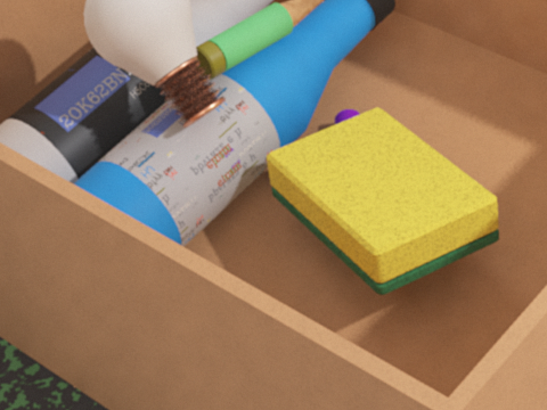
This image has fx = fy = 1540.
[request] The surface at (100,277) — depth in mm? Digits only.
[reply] 621
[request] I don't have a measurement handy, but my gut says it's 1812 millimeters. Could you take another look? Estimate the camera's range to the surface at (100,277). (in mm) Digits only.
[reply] 621
